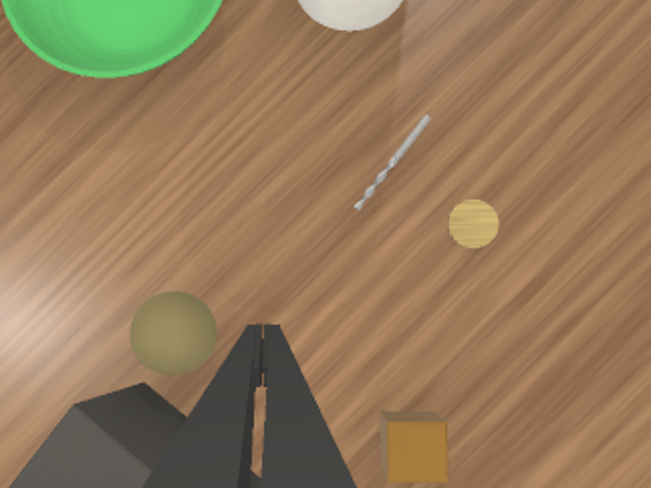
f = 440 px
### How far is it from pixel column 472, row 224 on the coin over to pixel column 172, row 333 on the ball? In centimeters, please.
15.4

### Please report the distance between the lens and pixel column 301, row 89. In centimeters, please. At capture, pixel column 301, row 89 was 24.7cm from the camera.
24.7

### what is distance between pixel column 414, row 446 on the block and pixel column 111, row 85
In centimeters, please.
24.6

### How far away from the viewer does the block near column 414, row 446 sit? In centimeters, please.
18.7

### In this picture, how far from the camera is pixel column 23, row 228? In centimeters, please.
23.2

